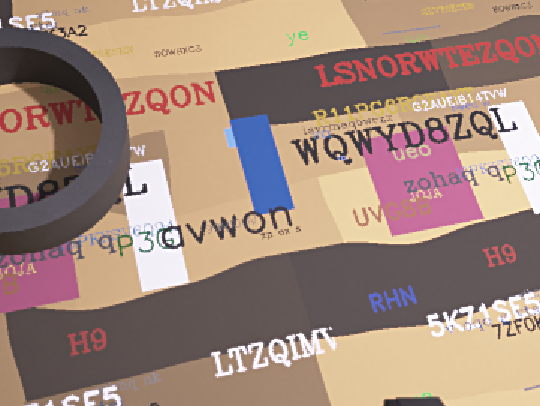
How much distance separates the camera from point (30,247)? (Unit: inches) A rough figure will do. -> 9
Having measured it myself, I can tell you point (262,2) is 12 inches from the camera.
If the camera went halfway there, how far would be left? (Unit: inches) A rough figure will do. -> 6
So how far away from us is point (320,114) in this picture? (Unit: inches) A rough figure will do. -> 11
